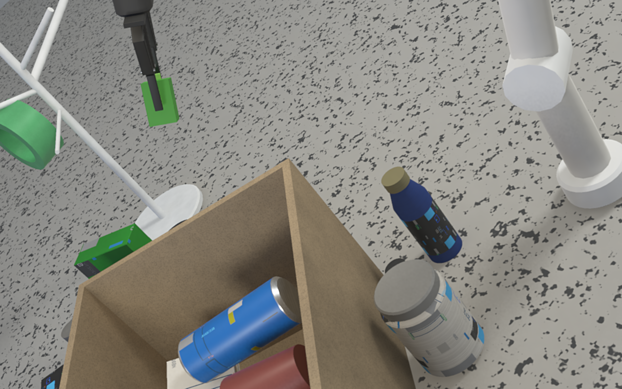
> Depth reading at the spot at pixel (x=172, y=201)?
The spot at pixel (x=172, y=201) is at a depth of 1488 mm.
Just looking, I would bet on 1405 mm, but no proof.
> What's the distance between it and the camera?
The spot at pixel (x=172, y=201) sits 1488 mm from the camera.
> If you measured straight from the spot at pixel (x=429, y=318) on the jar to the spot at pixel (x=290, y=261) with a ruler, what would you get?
The distance from the spot at pixel (x=429, y=318) on the jar to the spot at pixel (x=290, y=261) is 229 mm.
